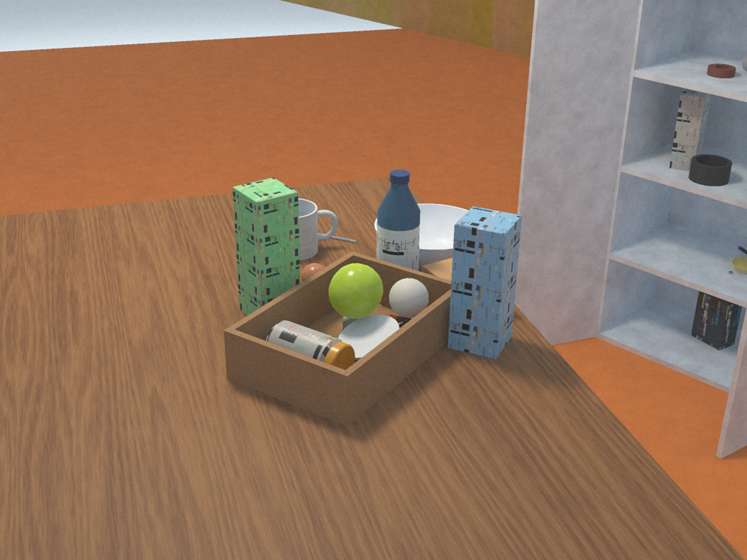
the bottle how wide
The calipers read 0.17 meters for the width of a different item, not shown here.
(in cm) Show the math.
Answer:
Depth ≈ 151.4 cm
Opposite edges: (377, 219), (419, 220)
Span in pixels = √((419 − 377)² + (220 − 219)²) = 42 px
Focal length ≈ 1000 px
Actual span = depth × span in pixels ÷ focal length = 151.4 × 42 ÷ 1000 = 6.4 cm
